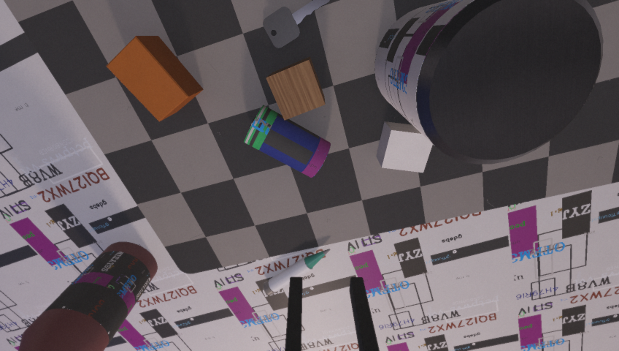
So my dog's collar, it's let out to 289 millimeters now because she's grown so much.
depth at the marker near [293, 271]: 295 millimeters
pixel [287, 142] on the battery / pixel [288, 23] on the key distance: 84 millimeters
